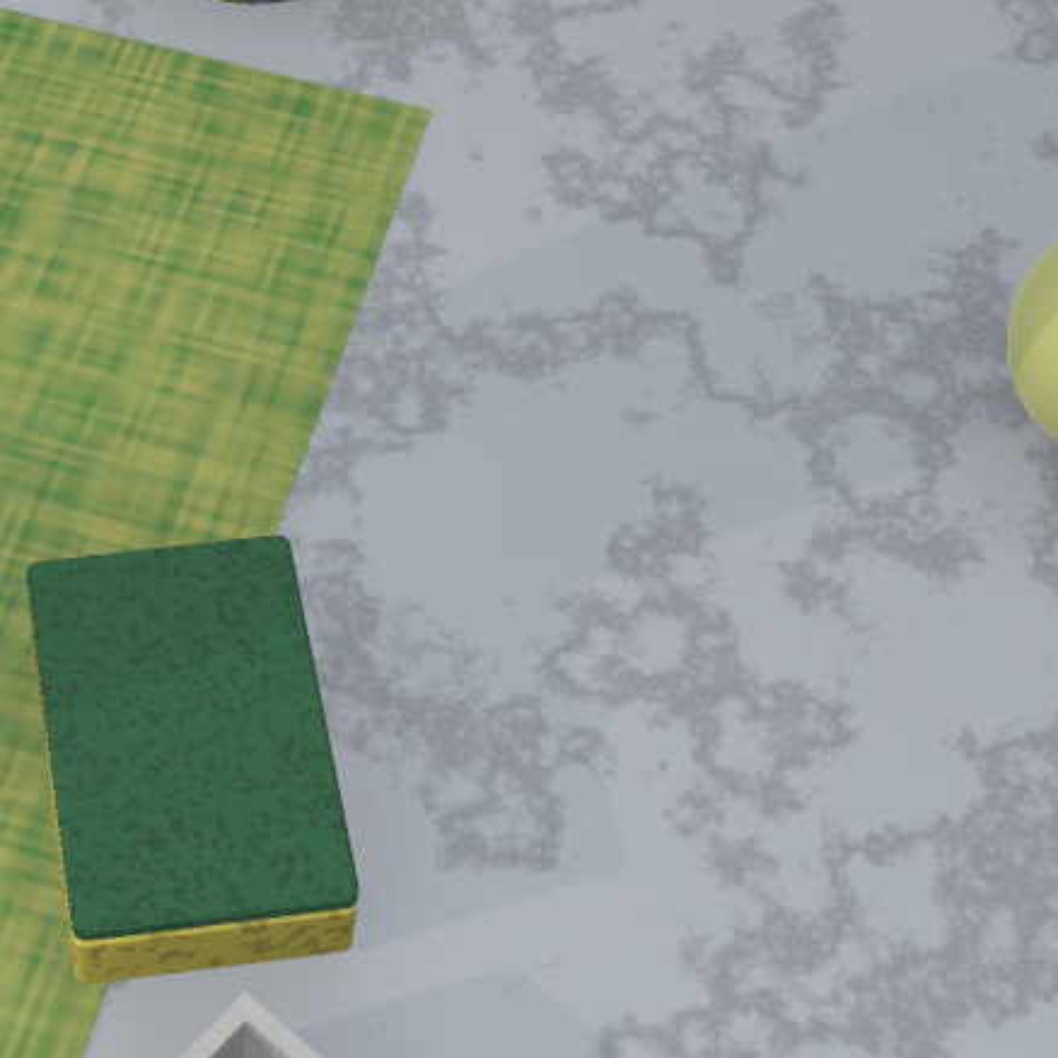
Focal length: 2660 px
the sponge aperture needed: 66 mm
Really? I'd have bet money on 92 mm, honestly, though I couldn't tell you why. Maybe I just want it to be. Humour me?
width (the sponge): 66 mm
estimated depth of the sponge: 626 mm
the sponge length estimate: 105 mm
